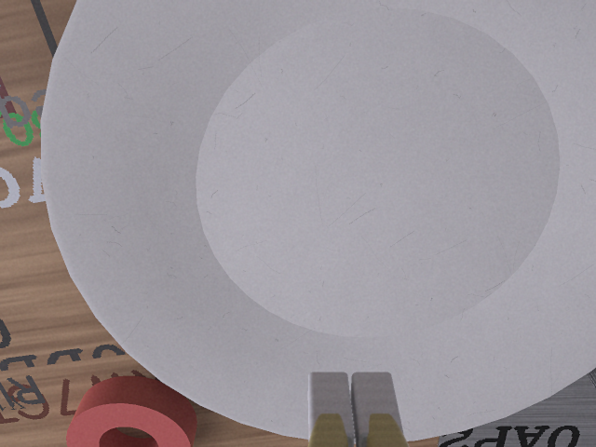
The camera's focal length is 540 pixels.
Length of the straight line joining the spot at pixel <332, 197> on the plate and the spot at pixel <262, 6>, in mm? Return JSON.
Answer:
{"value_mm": 82}
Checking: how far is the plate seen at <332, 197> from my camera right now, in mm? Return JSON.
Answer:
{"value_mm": 230}
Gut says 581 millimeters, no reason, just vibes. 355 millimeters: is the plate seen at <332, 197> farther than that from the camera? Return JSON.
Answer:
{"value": false}
